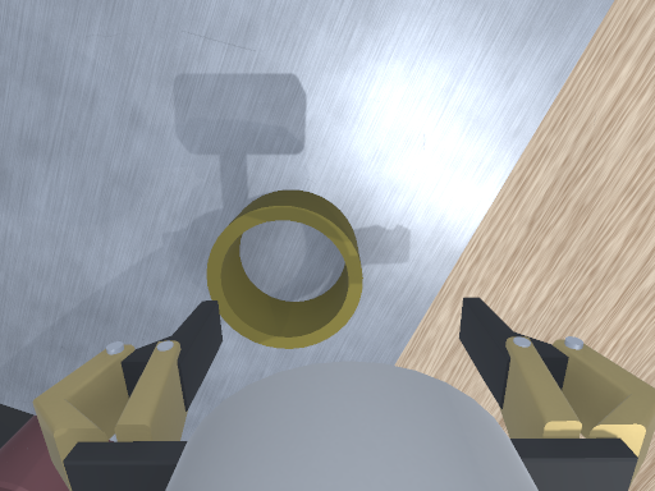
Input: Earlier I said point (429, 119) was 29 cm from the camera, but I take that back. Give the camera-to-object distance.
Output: roughly 23.9 cm
